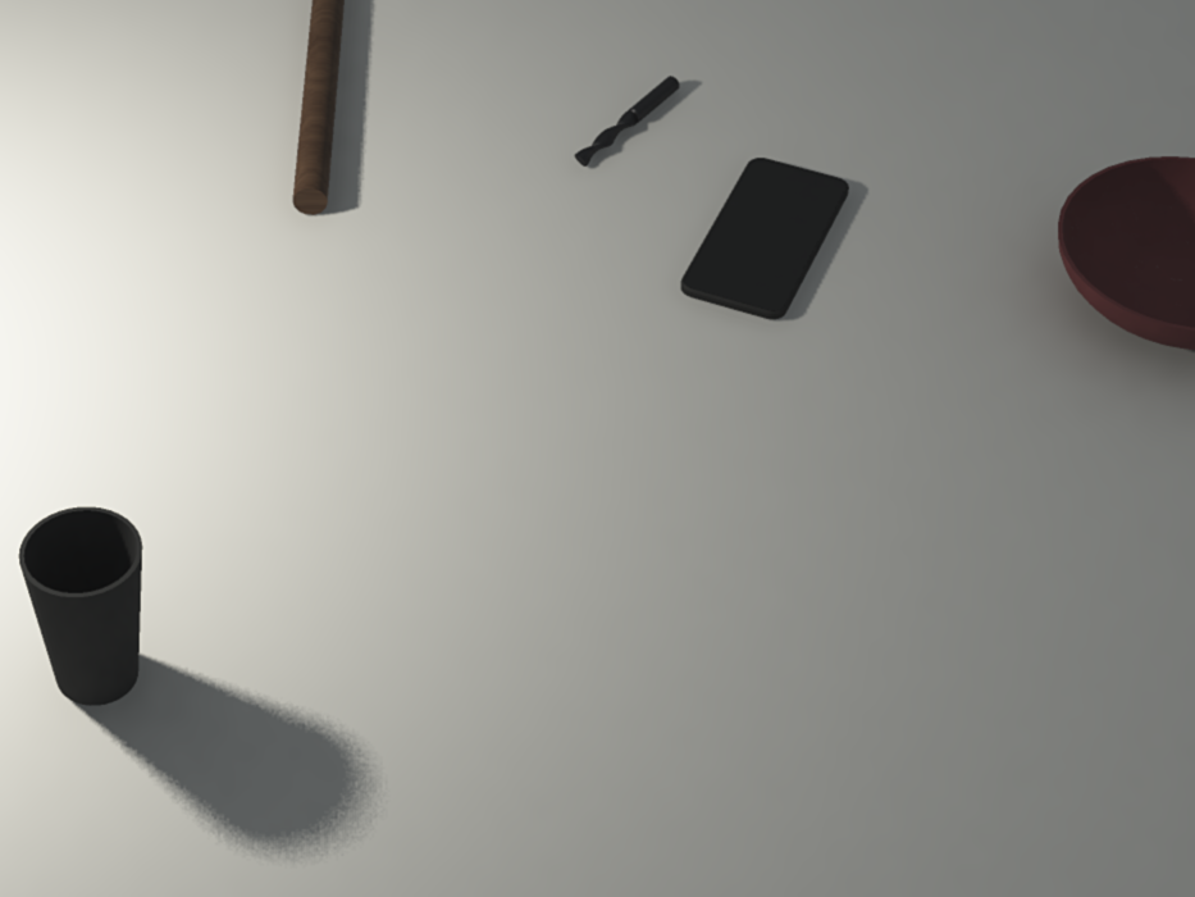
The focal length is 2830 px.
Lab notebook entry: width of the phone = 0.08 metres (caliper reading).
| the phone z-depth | 2.04 metres |
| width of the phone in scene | 0.08 metres |
